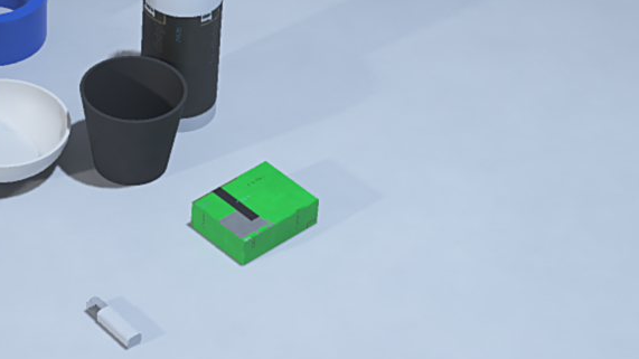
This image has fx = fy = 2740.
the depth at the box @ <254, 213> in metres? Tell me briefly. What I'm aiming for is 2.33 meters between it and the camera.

Roughly 2.22 meters from the viewpoint.

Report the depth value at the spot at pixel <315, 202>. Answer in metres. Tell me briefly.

About 2.24 meters.

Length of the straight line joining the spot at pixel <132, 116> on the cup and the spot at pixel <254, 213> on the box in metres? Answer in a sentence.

My estimate is 0.16 meters.

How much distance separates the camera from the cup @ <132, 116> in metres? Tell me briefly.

About 2.31 meters.

